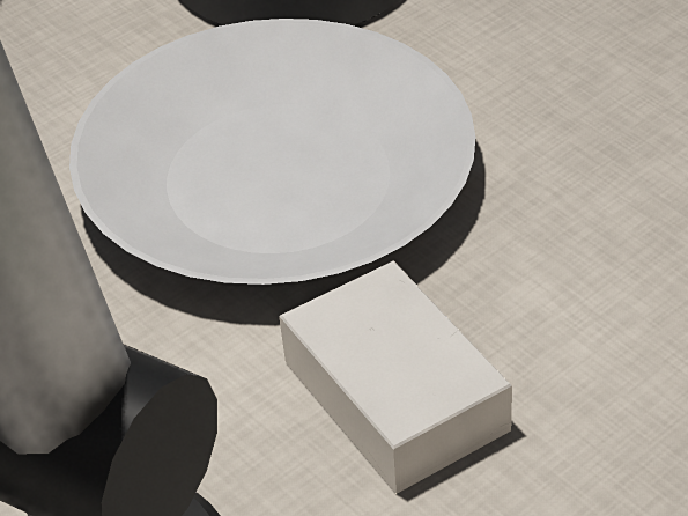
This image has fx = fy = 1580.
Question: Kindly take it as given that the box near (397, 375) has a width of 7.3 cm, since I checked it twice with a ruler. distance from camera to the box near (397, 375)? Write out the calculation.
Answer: Physical size = 7.3 cm, as given
Endpoints: (336, 422), (453, 324)
Size in pixels = sqrt((453 - 336)^2 + (422 - 324)^2) = 153 px
Distance from the camera = focal length * physical size / size in pixels = 1580 * 7.3 / 153 = 75.4 cm
